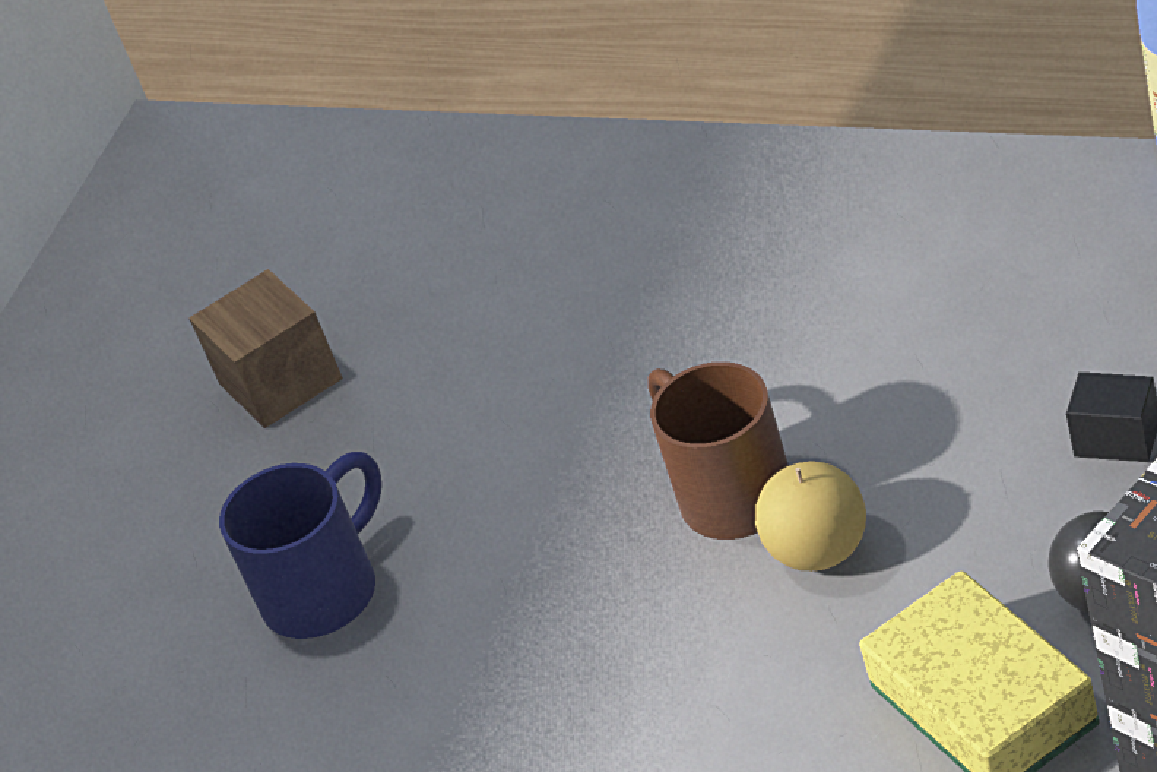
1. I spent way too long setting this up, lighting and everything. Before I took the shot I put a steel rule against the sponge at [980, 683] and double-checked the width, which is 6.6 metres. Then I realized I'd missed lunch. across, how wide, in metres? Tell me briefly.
About 0.08 metres, going by the photo. Is 6.6 metres a typo?
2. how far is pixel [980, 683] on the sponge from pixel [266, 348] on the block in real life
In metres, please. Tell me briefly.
~0.54 metres
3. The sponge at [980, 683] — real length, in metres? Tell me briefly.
My estimate is 0.12 metres.
